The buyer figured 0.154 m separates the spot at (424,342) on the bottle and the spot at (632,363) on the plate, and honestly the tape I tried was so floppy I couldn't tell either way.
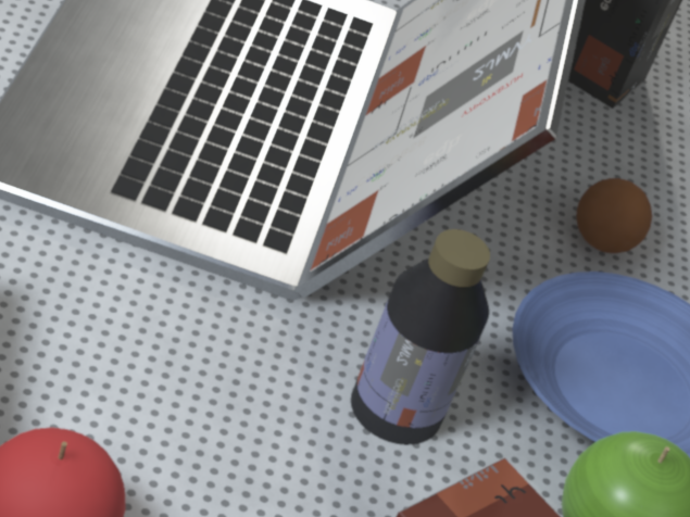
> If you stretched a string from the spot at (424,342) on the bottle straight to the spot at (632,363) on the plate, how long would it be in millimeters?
They're about 200mm apart.
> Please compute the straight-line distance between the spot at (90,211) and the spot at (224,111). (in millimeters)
Looks like 139mm.
